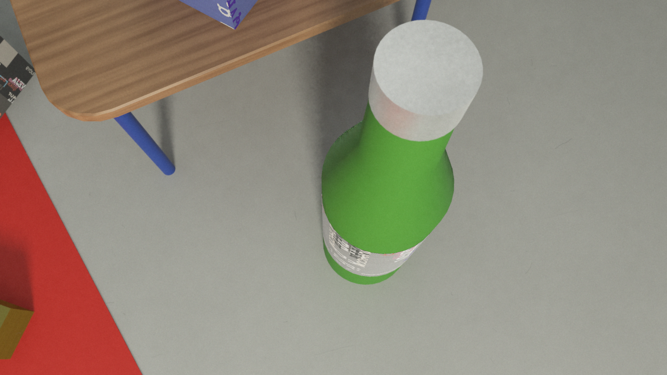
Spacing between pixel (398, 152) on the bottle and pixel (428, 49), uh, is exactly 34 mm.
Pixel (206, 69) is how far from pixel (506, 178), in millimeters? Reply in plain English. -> It comes to 232 mm.
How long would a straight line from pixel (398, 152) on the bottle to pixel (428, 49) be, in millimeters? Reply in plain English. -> Using the given value, 34 mm.
